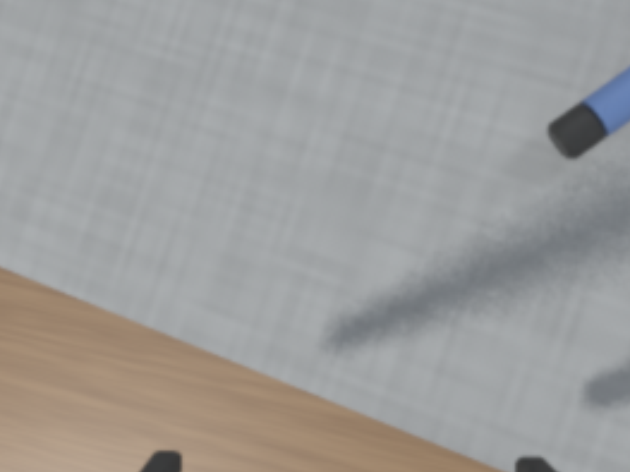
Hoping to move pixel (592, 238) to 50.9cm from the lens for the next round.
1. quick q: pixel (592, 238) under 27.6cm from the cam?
Yes.
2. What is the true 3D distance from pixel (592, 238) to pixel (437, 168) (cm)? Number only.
3.5
